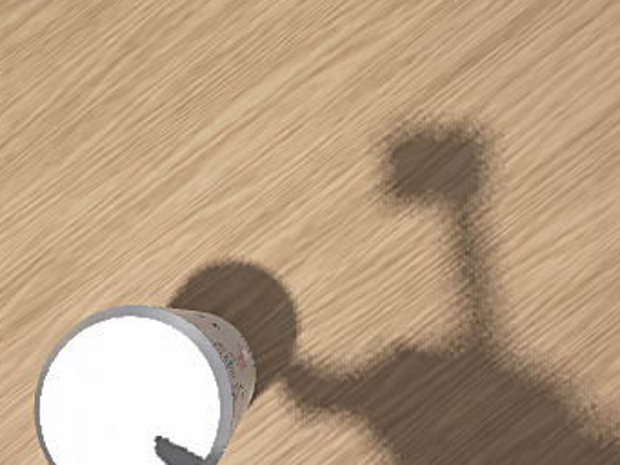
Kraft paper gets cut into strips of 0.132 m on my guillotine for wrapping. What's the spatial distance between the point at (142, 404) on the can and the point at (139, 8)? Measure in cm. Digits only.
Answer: 24.2
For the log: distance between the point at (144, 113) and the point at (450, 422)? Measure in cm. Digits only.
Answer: 23.3
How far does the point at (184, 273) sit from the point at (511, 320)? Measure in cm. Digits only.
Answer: 17.3
